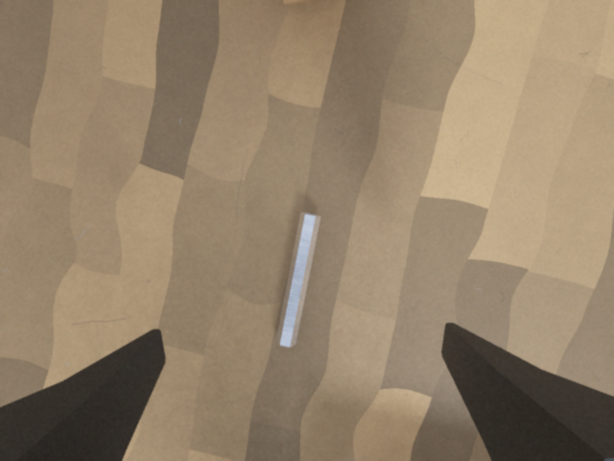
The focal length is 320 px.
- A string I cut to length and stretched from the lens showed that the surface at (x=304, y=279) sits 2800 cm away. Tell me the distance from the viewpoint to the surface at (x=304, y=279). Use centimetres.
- That 2800 cm doesn't fit this picture. I'd estimate 15 cm.
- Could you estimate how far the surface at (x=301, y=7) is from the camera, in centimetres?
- Roughly 14 cm.
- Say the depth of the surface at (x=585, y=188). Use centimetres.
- The surface at (x=585, y=188) sits about 14 cm away.
